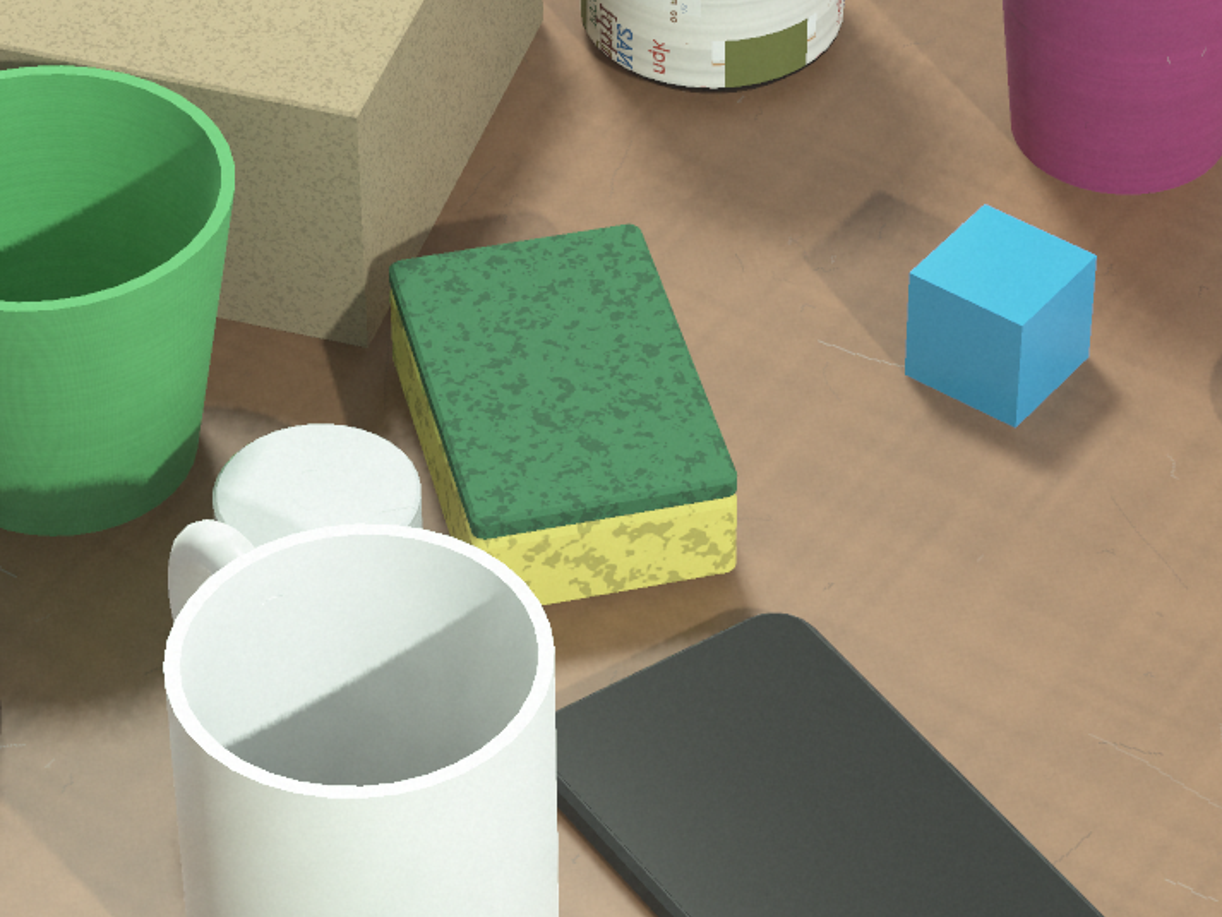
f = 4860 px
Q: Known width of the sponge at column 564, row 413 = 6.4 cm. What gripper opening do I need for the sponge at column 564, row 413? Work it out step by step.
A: Actual span = 6.4 cm (your figure)
So the width is 6.4 cm.
